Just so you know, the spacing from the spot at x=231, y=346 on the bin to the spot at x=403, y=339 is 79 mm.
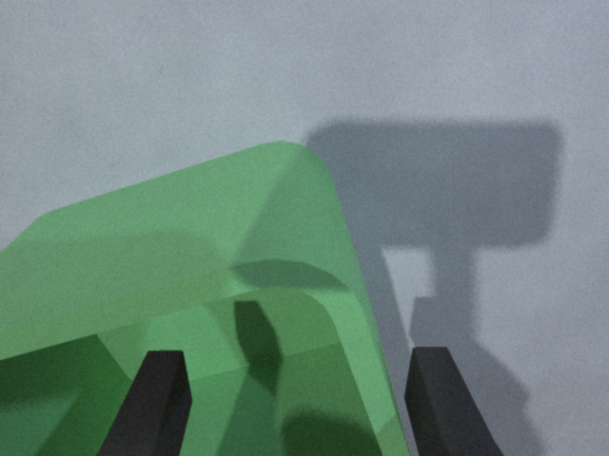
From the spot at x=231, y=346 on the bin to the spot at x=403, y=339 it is 79 mm.
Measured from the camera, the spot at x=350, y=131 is 154 mm away.
